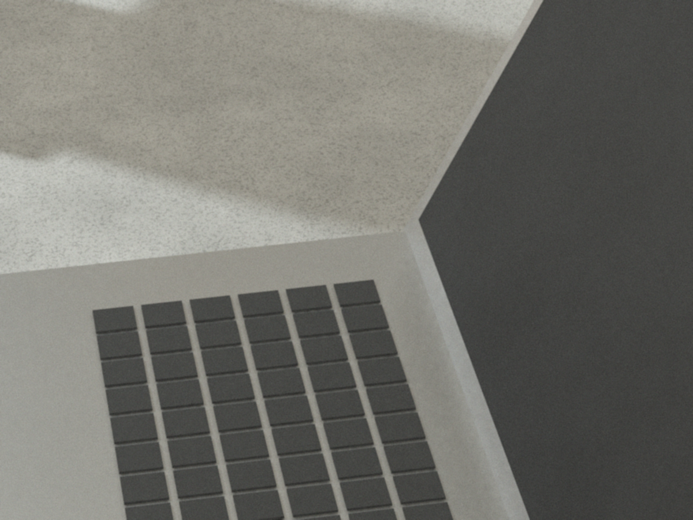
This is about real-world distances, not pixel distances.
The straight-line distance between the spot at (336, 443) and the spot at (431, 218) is 0.14 metres.
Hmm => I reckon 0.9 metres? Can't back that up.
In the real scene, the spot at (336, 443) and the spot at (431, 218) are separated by 0.14 metres, point to point.
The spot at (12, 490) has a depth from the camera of 1.01 metres.
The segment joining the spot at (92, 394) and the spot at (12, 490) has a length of 0.06 metres.
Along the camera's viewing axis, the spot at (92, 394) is 1.06 metres out.
